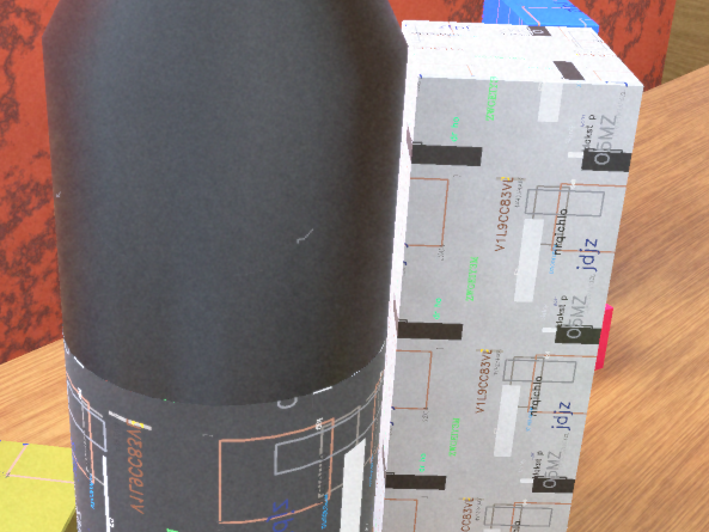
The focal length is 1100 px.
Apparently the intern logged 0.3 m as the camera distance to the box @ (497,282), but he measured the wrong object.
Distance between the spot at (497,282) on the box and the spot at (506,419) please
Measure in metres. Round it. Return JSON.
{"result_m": 0.06}
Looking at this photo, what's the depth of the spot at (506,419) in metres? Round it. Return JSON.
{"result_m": 0.4}
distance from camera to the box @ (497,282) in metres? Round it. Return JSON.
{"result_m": 0.37}
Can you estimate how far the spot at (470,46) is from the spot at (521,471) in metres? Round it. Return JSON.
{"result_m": 0.16}
